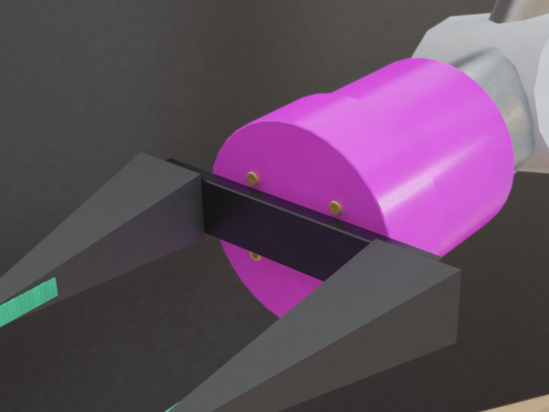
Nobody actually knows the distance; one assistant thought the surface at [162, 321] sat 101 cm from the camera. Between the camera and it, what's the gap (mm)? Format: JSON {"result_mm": 611}
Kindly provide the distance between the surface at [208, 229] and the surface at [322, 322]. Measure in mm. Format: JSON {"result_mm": 91}
